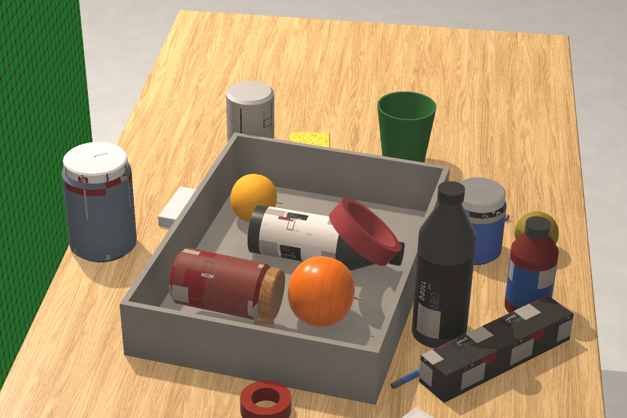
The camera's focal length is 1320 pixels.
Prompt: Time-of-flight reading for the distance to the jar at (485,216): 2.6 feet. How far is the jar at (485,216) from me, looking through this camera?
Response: Depth: 2.6 feet.

